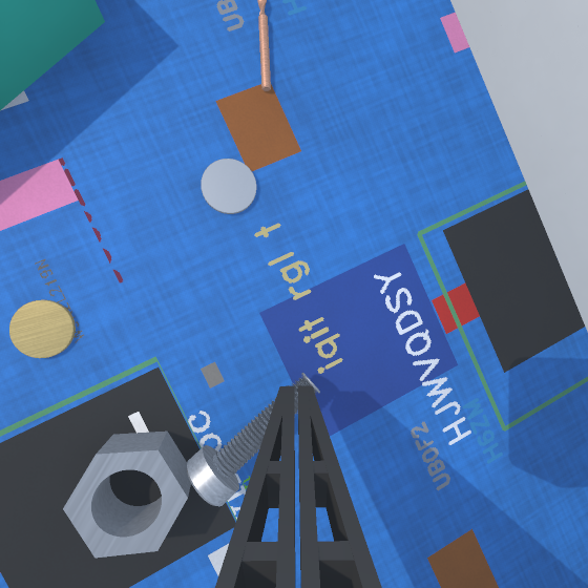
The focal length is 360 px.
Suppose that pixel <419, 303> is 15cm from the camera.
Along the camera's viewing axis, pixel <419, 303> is 15cm out.
